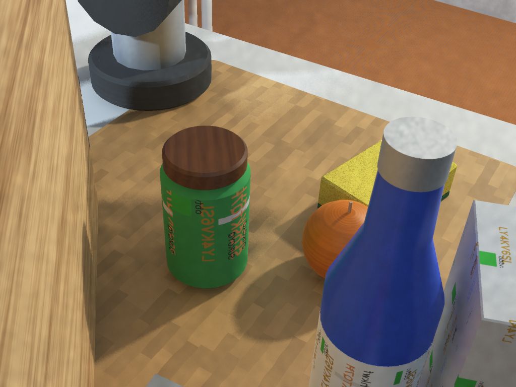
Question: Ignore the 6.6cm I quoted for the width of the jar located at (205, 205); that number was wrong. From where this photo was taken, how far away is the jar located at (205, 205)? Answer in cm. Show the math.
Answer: Real size ~ 6.2 cm
Endpoints: (162, 206), (249, 206)
Size in the image = 249 - 162 = 87 px
Focal length ~ 650 px
Depth = focal length * real size / size in the image = 650 * 6.2 / 87 = 46.3 cm
